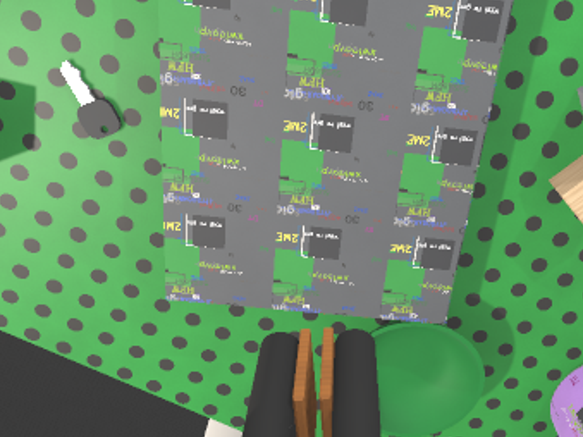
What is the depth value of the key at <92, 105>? ~319 mm
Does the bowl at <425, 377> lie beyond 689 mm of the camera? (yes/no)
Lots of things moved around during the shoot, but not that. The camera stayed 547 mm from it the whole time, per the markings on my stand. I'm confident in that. no
